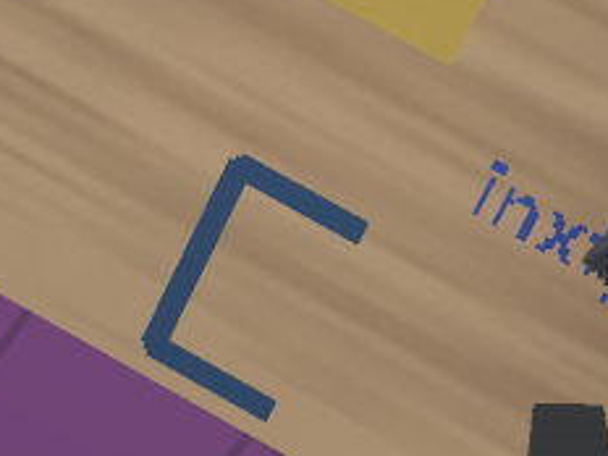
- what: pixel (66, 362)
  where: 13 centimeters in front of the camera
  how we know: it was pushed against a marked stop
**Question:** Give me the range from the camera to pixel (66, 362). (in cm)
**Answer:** 13 centimeters

